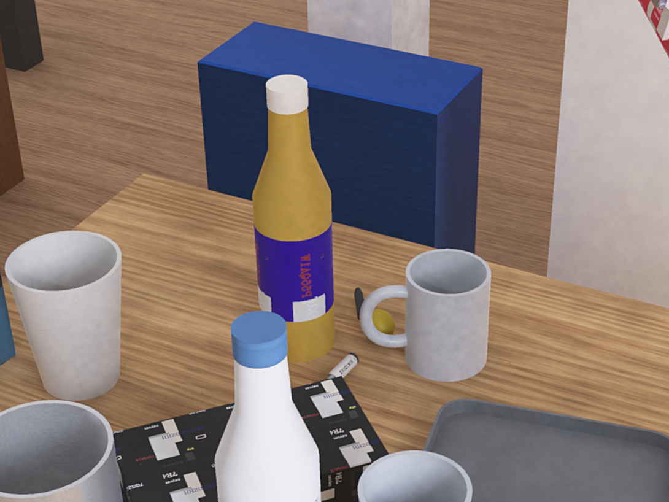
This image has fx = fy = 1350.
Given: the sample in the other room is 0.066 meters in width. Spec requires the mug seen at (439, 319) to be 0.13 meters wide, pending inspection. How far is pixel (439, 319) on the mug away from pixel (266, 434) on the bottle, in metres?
0.304 meters or so.
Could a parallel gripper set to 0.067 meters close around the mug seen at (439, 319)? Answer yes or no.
no
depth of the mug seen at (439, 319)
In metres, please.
Around 1.024 meters.
